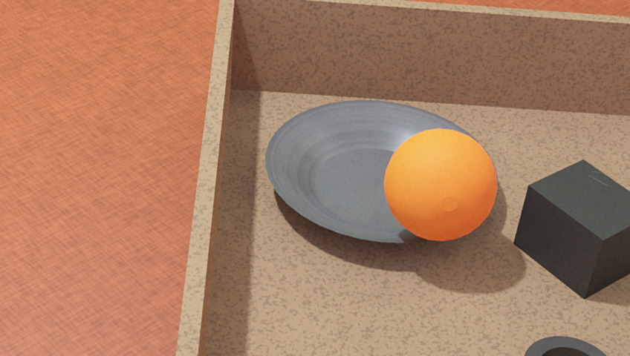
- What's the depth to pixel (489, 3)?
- 0.892 meters.
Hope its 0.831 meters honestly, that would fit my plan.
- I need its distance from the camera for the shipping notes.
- 0.892 meters.
